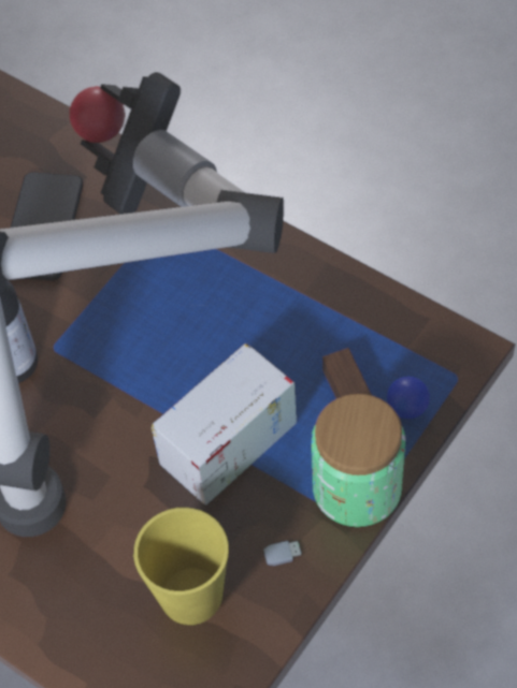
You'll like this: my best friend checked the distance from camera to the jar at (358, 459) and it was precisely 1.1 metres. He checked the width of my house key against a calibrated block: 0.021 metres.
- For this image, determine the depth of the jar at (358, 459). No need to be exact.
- 1.1 metres
